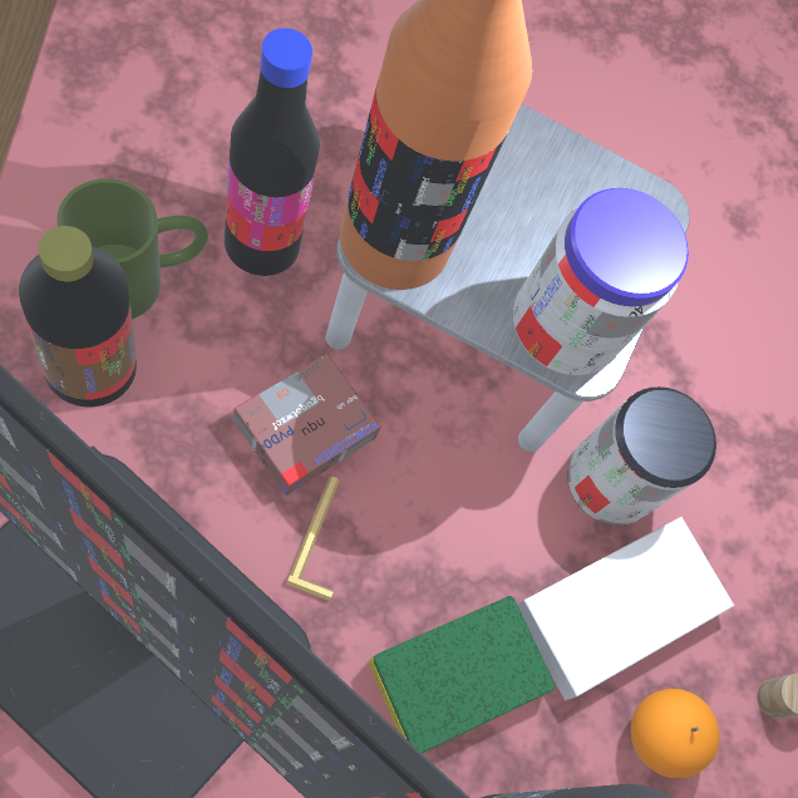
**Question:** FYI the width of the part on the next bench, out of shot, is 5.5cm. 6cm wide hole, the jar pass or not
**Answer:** no

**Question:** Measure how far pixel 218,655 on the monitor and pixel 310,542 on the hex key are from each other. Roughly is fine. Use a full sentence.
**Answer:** A string stretched from pixel 218,655 on the monitor to pixel 310,542 on the hex key would measure 35cm.

